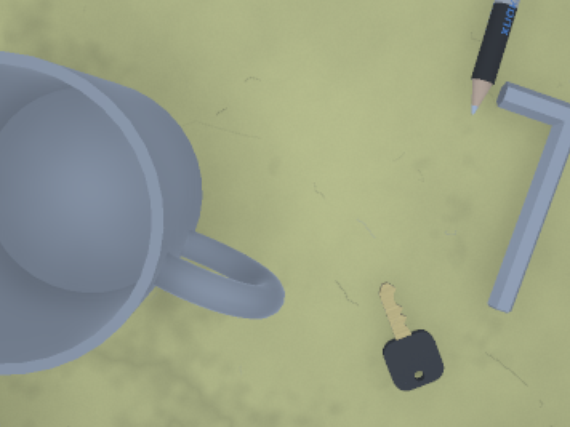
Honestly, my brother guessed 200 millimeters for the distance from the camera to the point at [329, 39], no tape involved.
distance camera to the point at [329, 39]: 257 millimeters
